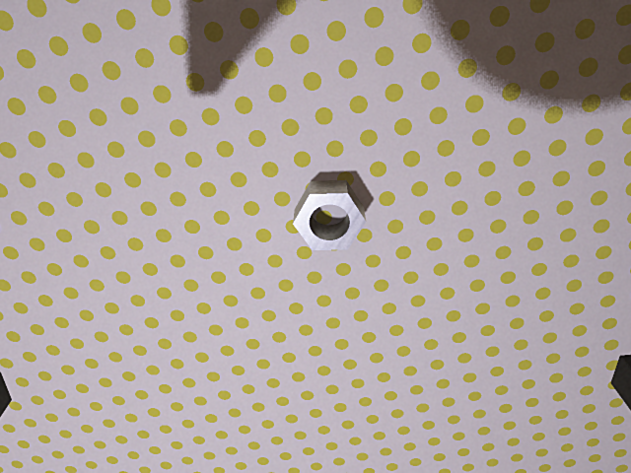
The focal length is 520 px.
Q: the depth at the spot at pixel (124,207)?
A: about 0.166 metres
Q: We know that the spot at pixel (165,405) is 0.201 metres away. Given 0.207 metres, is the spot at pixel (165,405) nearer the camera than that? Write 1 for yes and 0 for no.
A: 1
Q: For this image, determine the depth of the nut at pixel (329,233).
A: about 0.157 metres
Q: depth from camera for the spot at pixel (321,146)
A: about 0.149 metres
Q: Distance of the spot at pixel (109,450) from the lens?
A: about 0.214 metres
